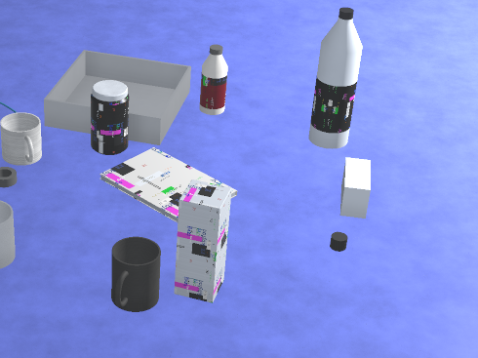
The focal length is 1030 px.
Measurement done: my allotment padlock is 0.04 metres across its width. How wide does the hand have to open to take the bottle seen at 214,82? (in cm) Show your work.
Depth ≈ 235.4 cm
Opposite edges: (201, 79), (226, 80)
Size in pixels = √((226 - 201)² + (80 - 79)²) = 25 px
Actual size = depth × size in pixels / focal length = 235.4 × 25 / 1030 = 5.7 cm
